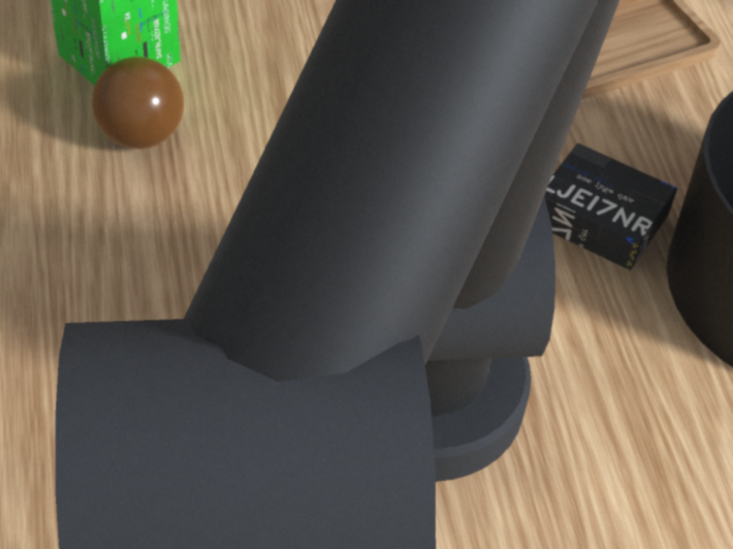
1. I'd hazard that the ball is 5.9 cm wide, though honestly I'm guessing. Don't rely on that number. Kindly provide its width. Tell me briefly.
Maybe 6.5 cm.
